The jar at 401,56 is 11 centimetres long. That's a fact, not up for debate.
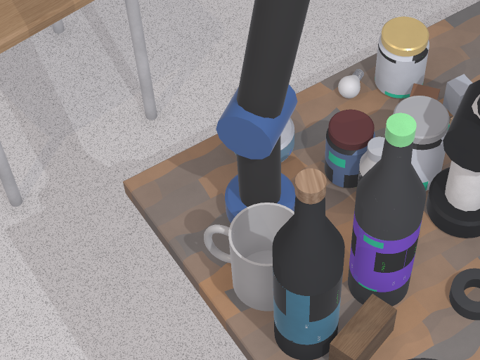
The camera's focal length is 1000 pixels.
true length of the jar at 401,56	11 centimetres
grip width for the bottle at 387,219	7.3 centimetres
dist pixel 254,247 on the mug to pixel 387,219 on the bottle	23.6 centimetres
